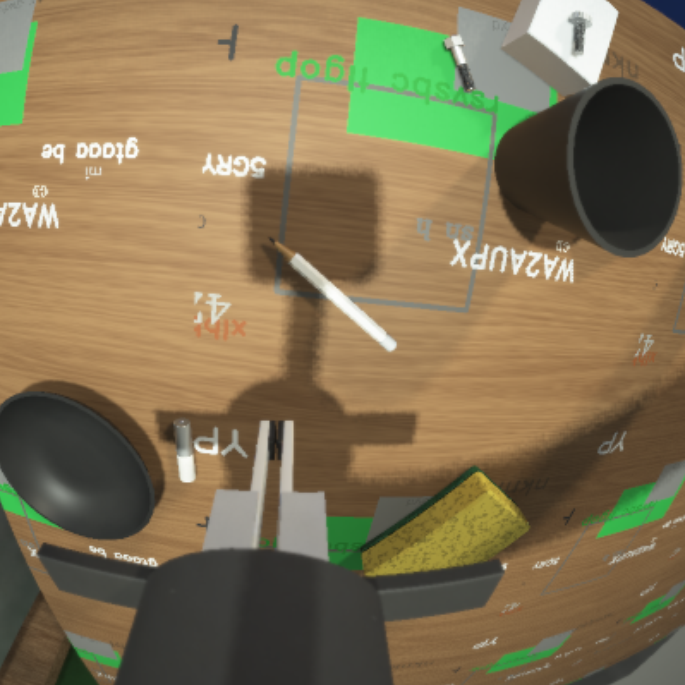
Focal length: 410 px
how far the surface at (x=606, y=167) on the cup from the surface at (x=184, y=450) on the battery 28.7 cm
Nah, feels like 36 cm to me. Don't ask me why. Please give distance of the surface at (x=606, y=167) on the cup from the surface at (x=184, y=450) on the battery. 28.7 cm
